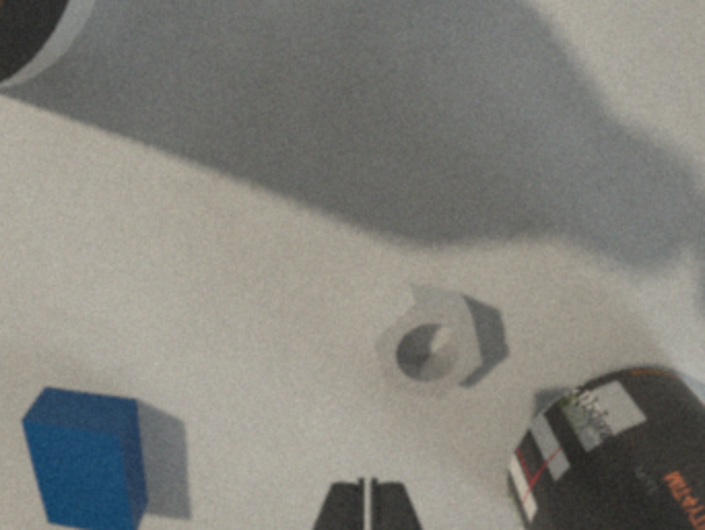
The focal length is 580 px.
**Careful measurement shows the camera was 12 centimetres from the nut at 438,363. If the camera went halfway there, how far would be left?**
That comes to 6 centimetres.

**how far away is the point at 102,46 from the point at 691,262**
Straight line: 13.5 centimetres.

